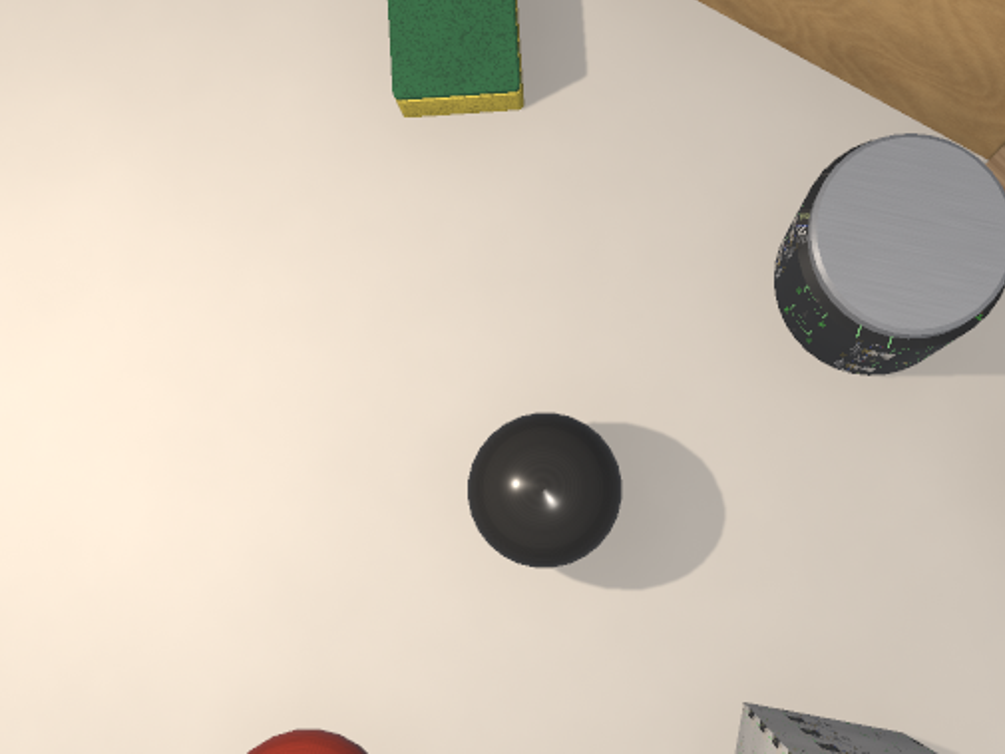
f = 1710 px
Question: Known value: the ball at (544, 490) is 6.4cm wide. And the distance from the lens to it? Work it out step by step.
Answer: Actual size ≈ 6.4 cm (given)
Endpoints: (468, 489), (619, 489)
Size in pixels = 619 − 468 = 151 px
Distance = focal length × actual size ÷ size in pixels = 1710 × 6.4 ÷ 151 = 72.5 cm
